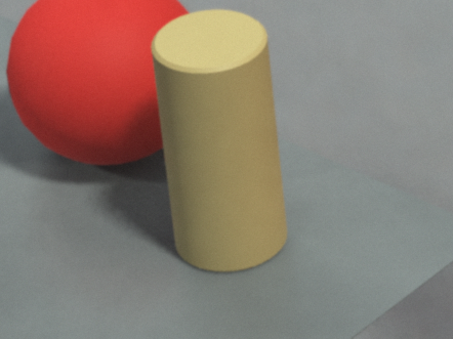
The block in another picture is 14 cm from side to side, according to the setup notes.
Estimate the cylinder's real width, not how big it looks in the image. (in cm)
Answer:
3.3
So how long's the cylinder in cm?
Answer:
7.9
